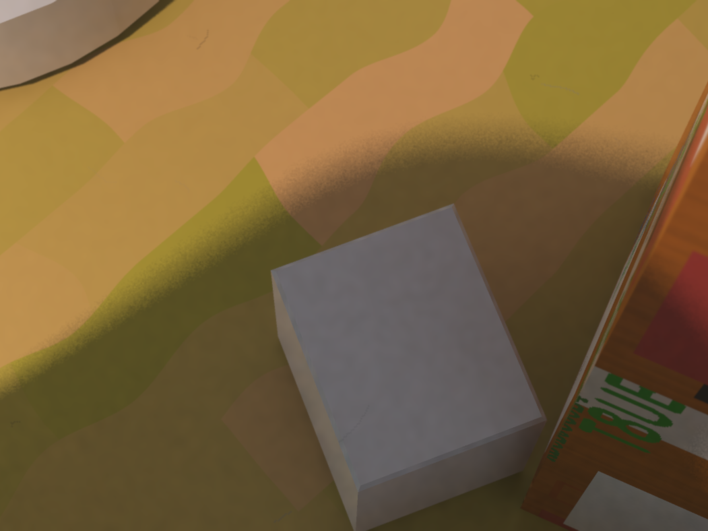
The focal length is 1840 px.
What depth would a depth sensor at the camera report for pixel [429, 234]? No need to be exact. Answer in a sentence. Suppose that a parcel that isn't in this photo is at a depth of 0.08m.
The range from the camera to pixel [429, 234] is 0.31m.
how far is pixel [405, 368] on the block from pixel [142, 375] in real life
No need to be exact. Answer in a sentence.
The Euclidean distance from pixel [405, 368] on the block to pixel [142, 375] measures 0.07m.
